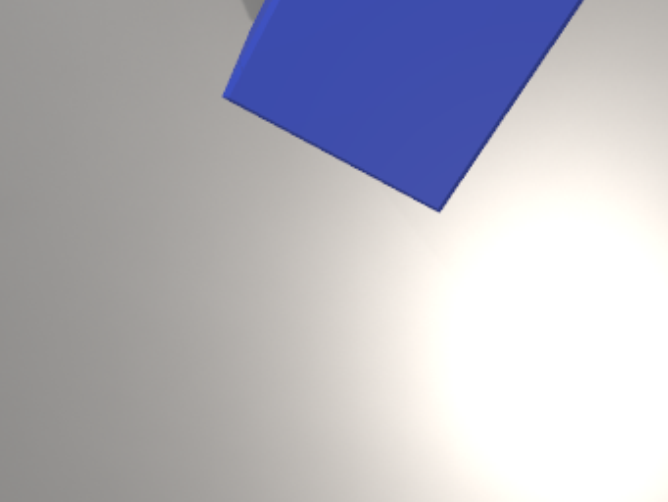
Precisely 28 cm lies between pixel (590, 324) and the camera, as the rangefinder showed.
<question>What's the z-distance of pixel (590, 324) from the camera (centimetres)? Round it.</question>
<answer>28 cm from the camera.</answer>
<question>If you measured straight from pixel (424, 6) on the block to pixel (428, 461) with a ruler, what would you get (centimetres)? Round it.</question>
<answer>I get 15 cm.</answer>
